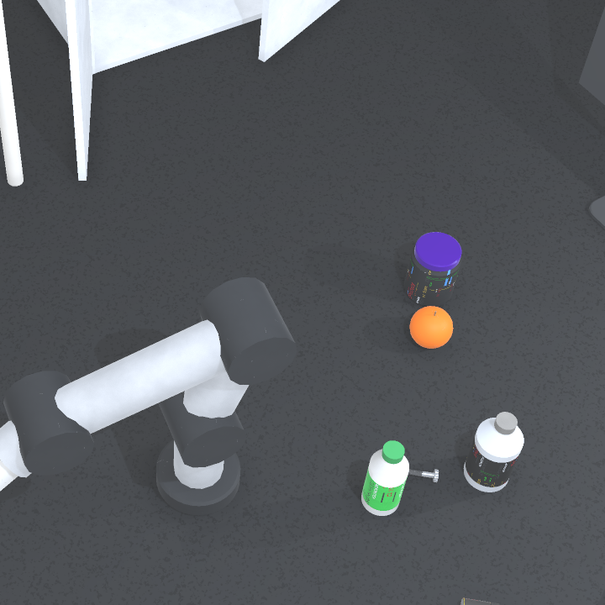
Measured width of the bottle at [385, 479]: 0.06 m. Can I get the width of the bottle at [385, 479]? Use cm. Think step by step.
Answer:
Physical size = 6.0 cm (from the question)
So the width is 6.0 cm.
